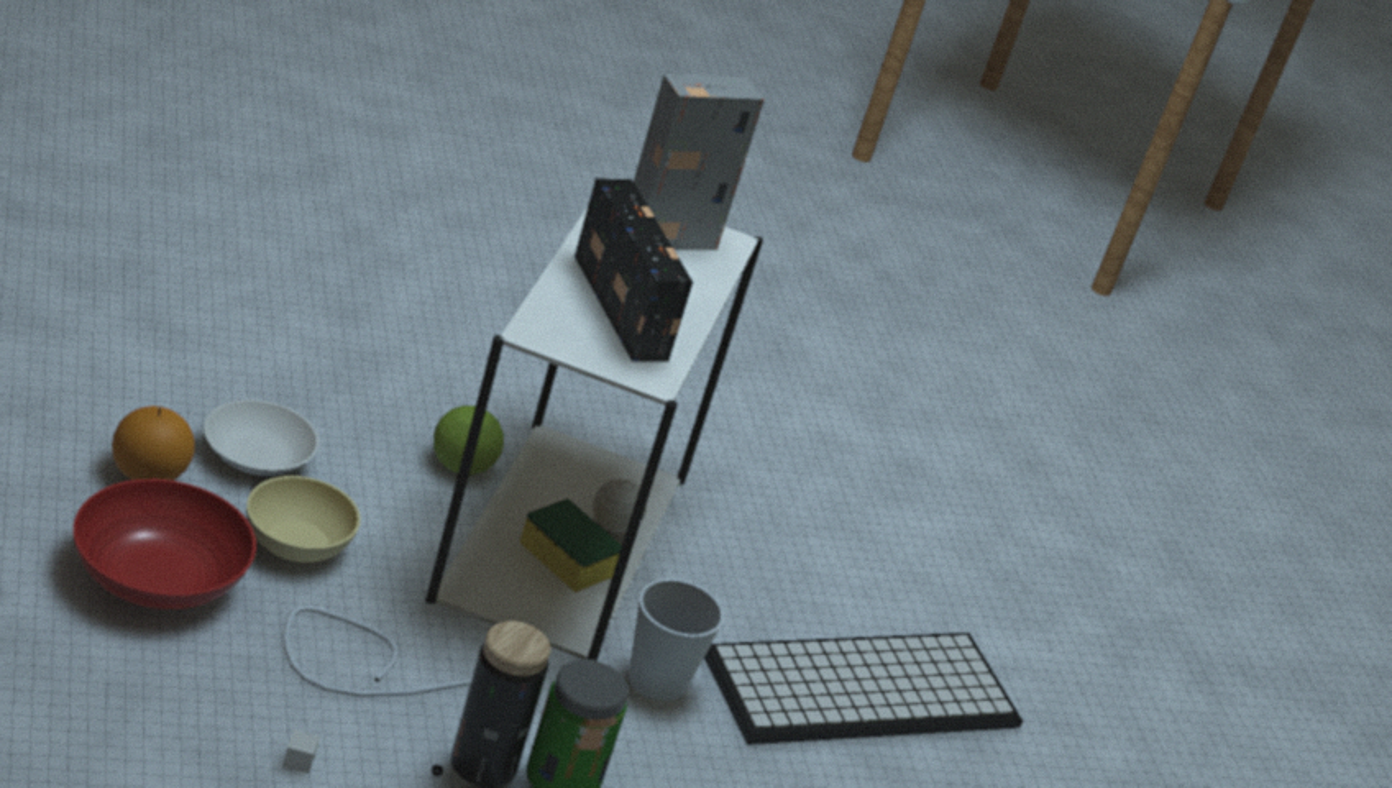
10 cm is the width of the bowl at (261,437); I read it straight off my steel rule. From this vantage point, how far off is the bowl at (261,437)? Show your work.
Real size = 10.0 cm (your figure)
Edges: (203, 429), (317, 445)
Size in pixels = √((317 − 203)² + (445 − 429)²) = 115 px
Focal length ≈ 2490 px
Distance = focal length × real size / size in pixels = 2490 × 10.0 / 115 = 216.5 cm
